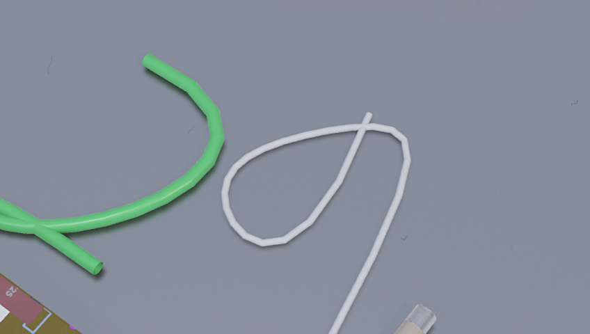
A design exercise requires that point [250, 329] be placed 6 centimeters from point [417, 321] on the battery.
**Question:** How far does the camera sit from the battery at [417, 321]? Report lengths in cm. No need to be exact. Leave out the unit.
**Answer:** 51

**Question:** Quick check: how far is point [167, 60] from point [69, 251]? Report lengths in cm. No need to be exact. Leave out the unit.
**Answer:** 11

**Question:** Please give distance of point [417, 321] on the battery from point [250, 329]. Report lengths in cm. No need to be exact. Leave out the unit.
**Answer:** 7

